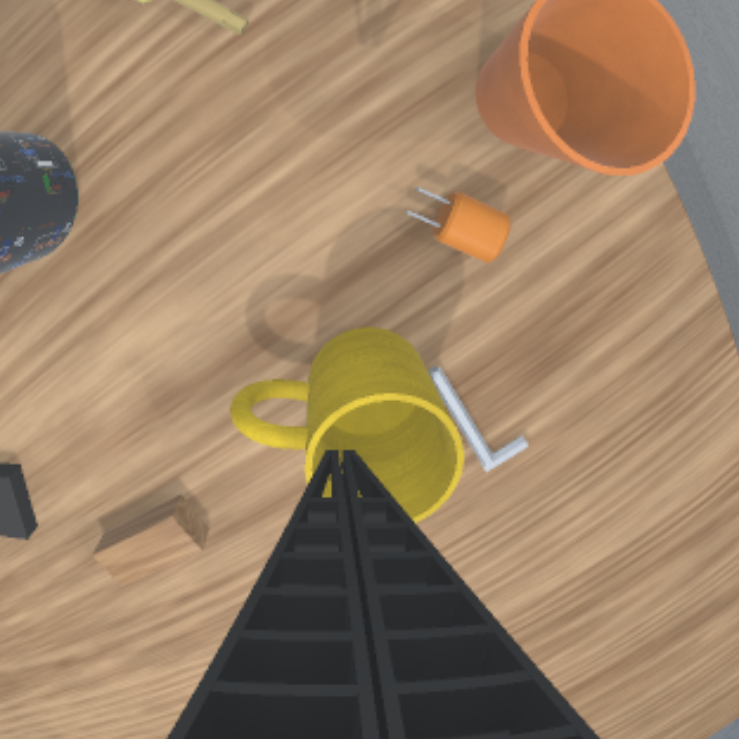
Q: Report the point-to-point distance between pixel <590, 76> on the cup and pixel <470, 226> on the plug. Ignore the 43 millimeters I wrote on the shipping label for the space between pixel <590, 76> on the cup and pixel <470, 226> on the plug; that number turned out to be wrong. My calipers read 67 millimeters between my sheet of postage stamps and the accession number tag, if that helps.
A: About 101 millimeters.
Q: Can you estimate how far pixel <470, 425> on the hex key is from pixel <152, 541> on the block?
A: About 204 millimeters.
